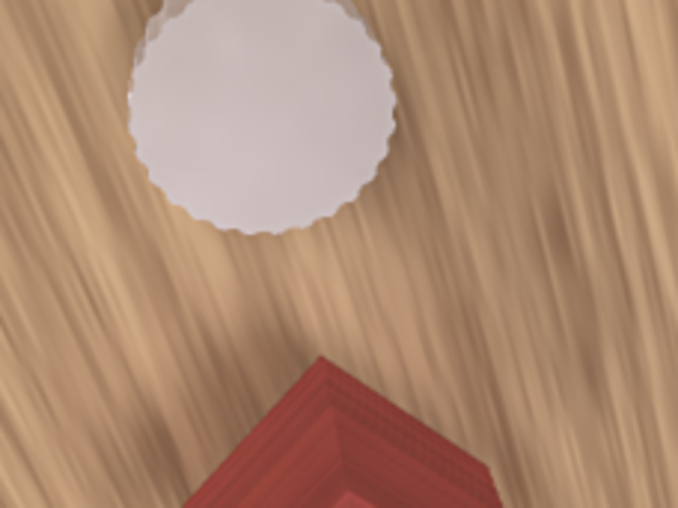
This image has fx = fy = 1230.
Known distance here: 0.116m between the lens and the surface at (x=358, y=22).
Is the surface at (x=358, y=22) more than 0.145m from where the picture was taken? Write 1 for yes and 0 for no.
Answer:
0
